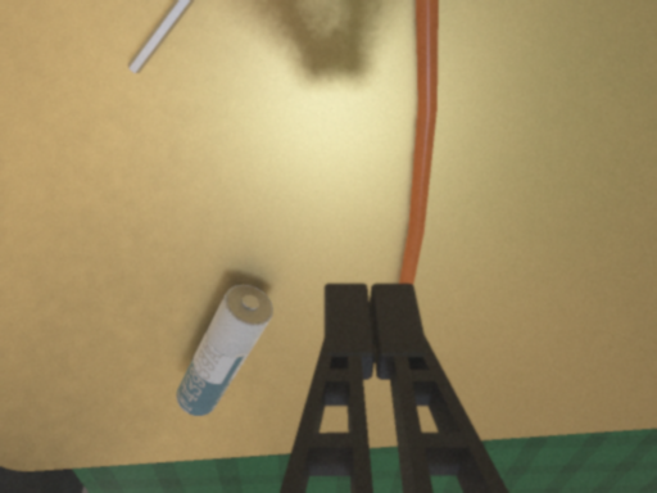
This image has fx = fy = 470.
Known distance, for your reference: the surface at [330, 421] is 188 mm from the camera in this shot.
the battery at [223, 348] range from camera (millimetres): 131
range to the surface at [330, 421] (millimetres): 188
